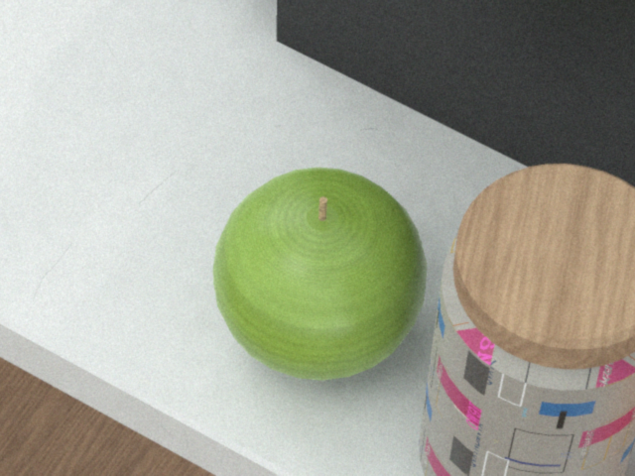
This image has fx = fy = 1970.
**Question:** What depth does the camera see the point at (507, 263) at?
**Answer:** Roughly 56.1 cm.

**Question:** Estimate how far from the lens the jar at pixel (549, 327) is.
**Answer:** About 54.9 cm from the camera.

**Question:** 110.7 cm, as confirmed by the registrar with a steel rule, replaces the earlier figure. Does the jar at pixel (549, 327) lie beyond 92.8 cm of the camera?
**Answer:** Yep

